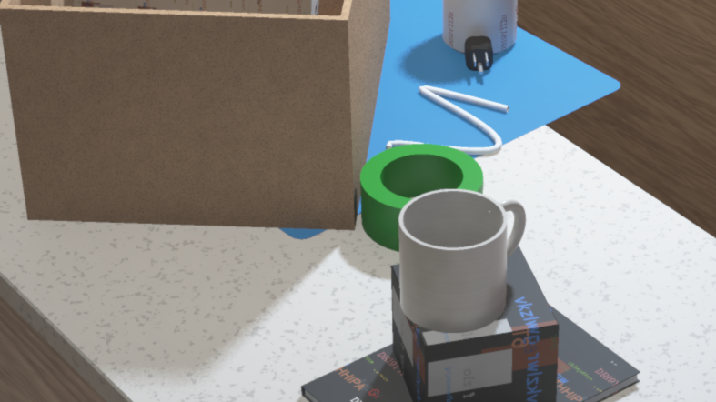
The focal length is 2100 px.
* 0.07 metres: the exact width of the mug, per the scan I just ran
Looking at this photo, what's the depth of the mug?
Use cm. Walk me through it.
Actual size ≈ 7.0 cm (from the question)
Endpoints: (399, 261), (506, 261)
Size in the image = 506 - 399 = 107 px
Depth = focal length * actual size / size in the image = 2100 * 7.0 / 107 = 137.4 cm
